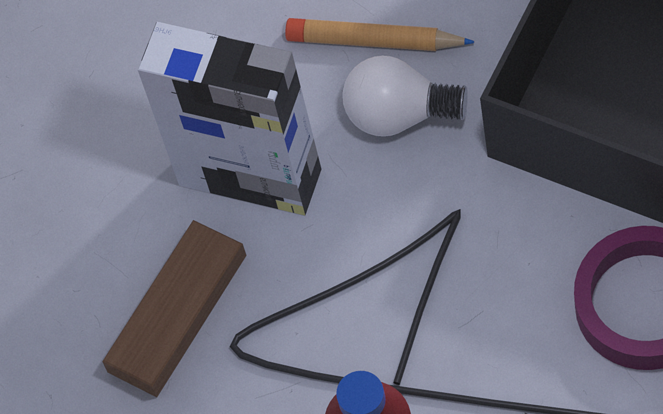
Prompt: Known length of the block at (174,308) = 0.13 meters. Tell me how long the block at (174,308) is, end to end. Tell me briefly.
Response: It's 0.13 meters long.

